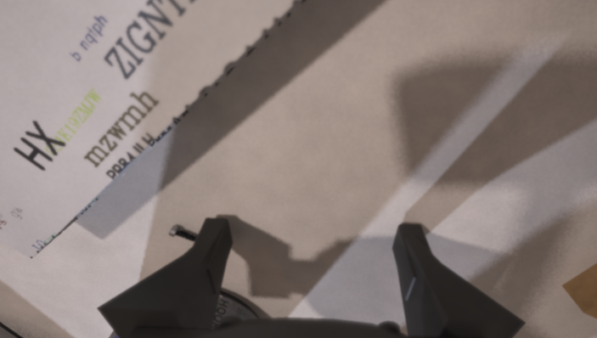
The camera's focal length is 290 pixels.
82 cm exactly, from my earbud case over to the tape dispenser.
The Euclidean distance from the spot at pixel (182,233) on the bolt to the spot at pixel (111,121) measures 5.9 cm.
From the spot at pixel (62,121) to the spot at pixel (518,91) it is 12.5 cm.
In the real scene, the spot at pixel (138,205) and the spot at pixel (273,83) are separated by 7.6 cm, point to point.
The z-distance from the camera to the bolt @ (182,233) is 12 cm.
